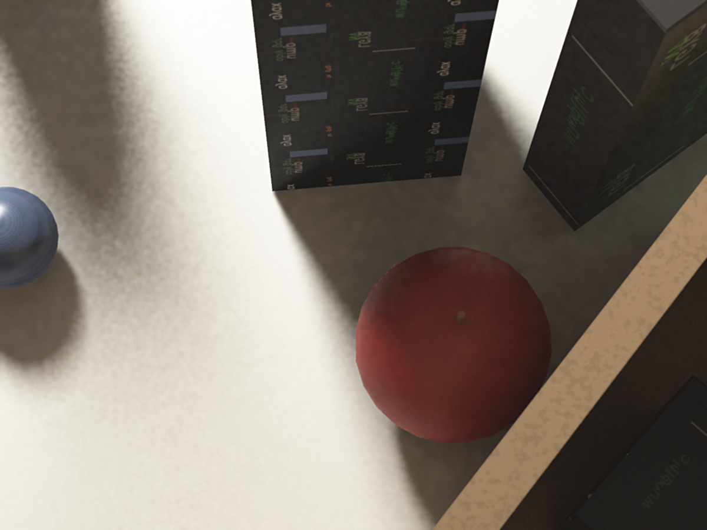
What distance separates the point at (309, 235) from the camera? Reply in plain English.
665 mm, roughly.
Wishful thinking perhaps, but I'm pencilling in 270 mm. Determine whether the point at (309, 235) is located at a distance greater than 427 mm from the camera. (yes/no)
yes
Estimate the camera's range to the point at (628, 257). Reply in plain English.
664 mm, roughly.
